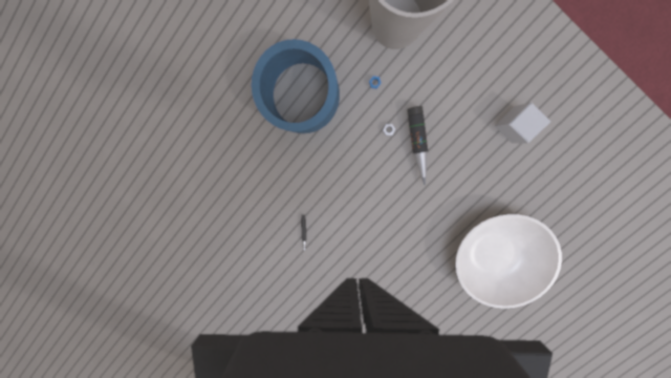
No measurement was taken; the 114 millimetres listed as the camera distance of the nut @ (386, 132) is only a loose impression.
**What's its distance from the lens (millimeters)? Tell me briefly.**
The depth at the nut @ (386, 132) is 305 millimetres.

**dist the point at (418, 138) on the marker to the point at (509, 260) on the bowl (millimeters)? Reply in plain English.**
Straight-line distance, the point at (418, 138) on the marker to the point at (509, 260) on the bowl: 204 millimetres.

